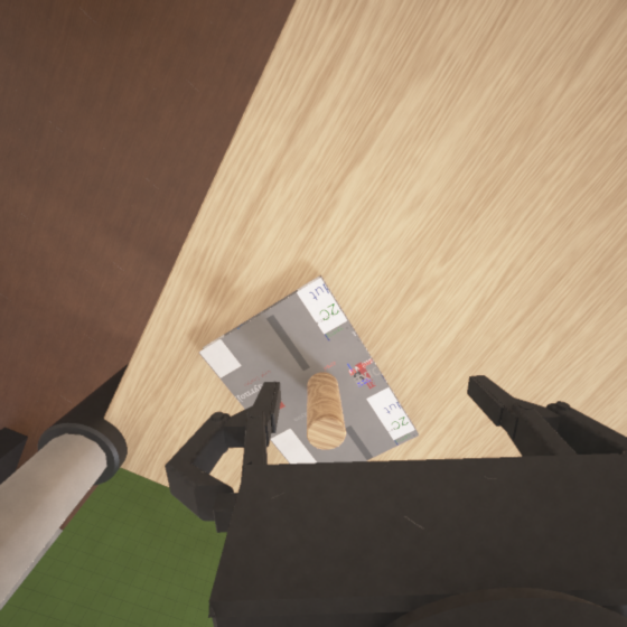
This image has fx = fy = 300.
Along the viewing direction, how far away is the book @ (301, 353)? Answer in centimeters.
30.8
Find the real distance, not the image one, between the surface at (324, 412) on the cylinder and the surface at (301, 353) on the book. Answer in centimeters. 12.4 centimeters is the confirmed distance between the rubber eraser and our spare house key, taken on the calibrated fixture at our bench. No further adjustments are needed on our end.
7.5
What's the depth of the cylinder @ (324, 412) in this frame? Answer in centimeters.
25
